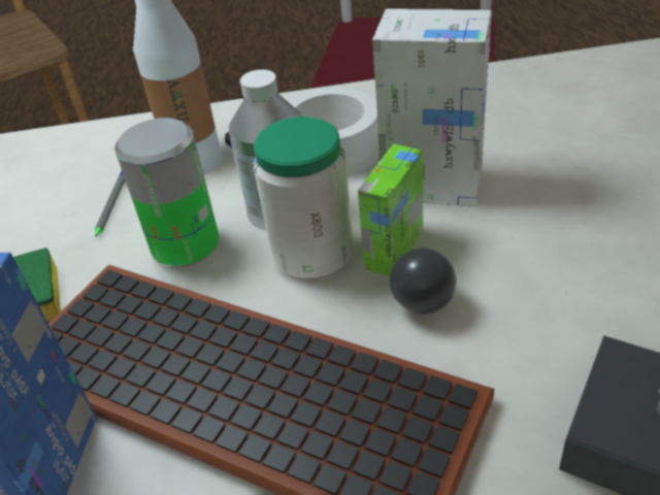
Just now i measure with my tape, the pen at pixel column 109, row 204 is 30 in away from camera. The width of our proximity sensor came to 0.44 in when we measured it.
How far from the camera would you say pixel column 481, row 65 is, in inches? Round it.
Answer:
24
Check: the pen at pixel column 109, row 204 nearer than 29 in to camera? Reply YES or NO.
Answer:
NO
